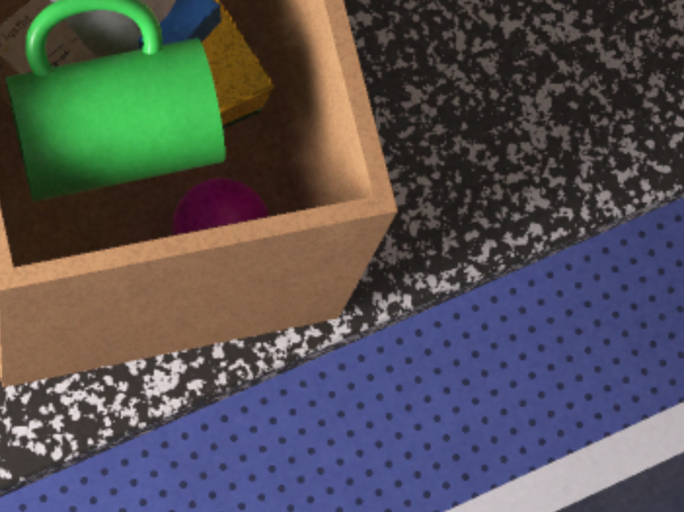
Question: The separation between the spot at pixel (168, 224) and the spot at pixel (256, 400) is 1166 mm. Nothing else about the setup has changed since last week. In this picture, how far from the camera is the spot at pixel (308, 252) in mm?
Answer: 1486

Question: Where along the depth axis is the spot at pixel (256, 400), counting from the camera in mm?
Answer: 2856

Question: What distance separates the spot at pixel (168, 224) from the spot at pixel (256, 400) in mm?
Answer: 1166

